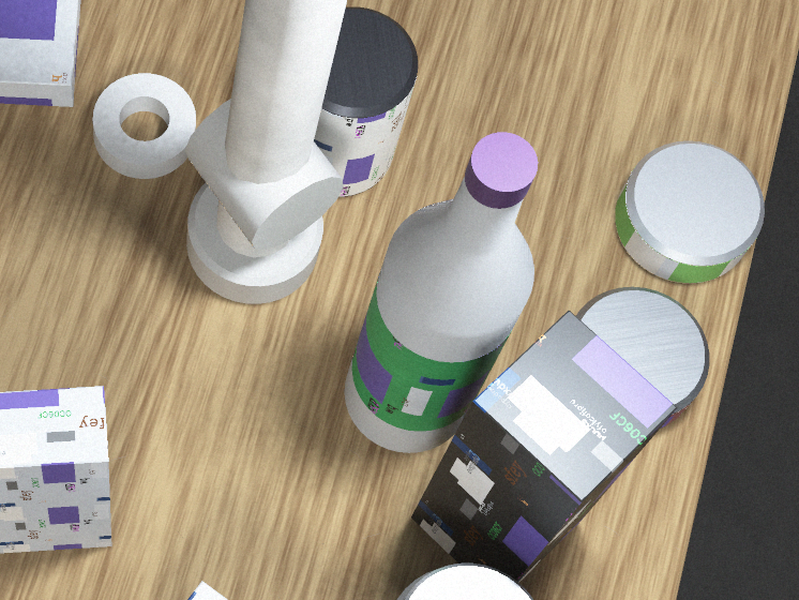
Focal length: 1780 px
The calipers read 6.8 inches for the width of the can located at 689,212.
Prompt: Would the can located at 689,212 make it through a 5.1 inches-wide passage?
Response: No.

